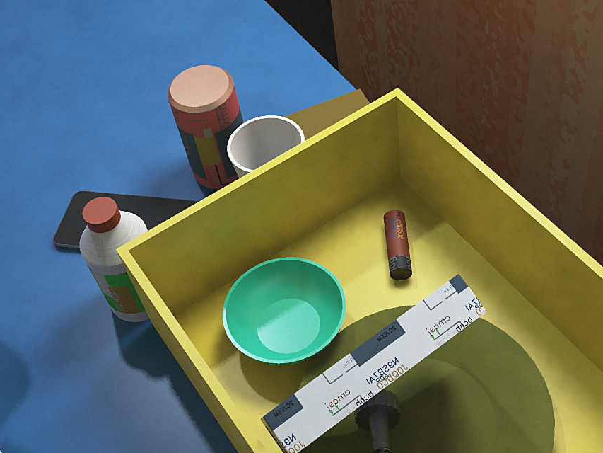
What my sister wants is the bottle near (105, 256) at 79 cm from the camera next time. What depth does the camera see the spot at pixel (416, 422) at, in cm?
around 74.8 centimeters
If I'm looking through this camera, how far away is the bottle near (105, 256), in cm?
around 77.9 centimeters
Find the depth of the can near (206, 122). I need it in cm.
around 86.1 centimeters
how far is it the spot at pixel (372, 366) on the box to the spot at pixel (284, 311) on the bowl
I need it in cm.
around 20 centimeters
